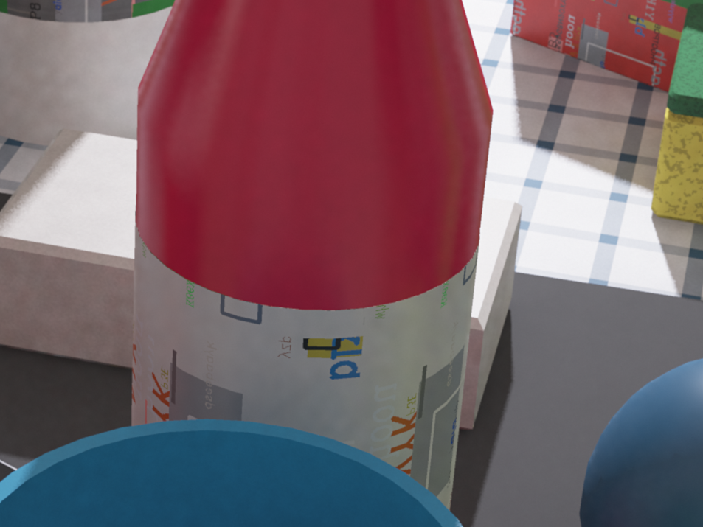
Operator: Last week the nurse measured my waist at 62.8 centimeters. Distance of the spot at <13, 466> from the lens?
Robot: 50.3 centimeters
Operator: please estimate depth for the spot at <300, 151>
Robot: 34.2 centimeters
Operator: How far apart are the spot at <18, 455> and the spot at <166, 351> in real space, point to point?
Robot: 14.6 centimeters
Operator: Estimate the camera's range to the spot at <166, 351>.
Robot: 37.2 centimeters
